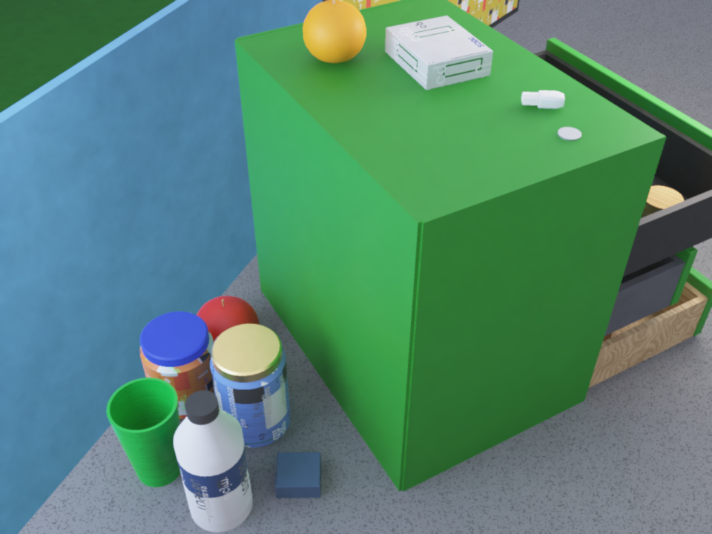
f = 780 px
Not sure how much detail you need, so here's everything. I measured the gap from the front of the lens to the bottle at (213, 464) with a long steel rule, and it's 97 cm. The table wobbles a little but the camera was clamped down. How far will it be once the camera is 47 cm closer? 50 cm
